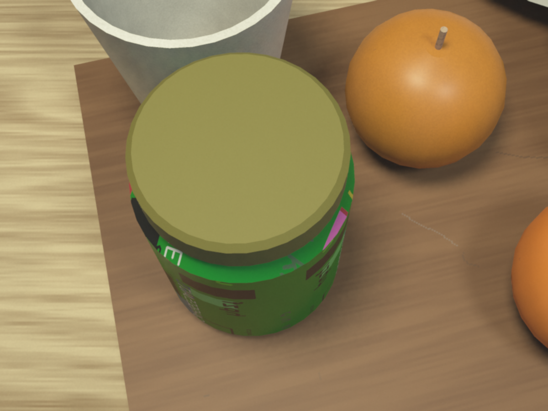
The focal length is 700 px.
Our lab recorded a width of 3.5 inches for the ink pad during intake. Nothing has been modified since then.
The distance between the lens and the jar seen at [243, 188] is 7.4 inches.
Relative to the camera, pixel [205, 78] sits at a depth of 7.9 inches.
